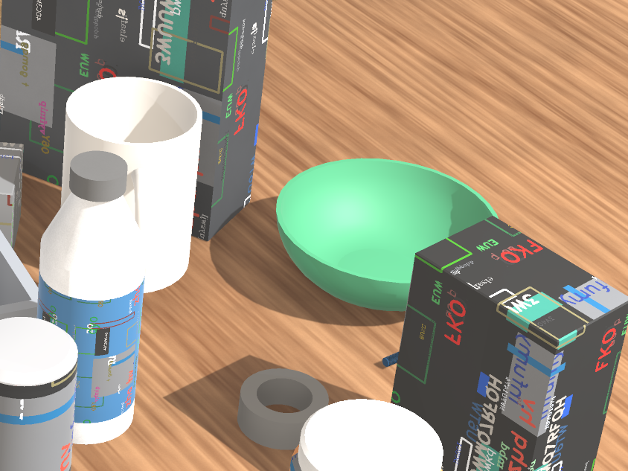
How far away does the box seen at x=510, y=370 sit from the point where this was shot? 105.7 centimeters
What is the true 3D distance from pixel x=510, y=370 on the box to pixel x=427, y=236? 29.7 centimeters
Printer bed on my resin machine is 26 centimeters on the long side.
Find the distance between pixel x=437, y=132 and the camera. 148.2 centimeters
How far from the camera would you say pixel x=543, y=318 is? 104.1 centimeters
